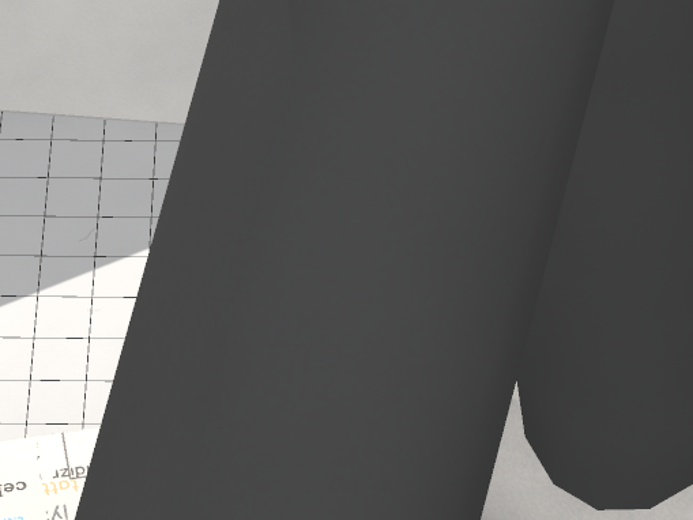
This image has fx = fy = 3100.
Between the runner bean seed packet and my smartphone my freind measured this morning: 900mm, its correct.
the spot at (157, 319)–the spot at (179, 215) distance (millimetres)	14
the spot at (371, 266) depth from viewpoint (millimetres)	375
